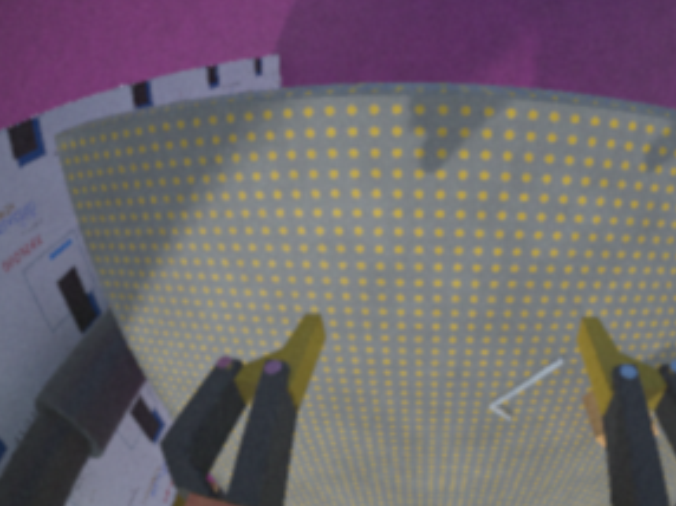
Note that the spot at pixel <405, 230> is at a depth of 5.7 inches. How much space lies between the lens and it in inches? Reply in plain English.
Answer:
The camera is 5.7 inches from the spot at pixel <405, 230>.
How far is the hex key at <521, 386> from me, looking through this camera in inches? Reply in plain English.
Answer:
It's 6.7 inches away.
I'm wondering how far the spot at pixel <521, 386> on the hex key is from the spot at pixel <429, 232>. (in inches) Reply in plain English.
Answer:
It comes to 3.7 inches.
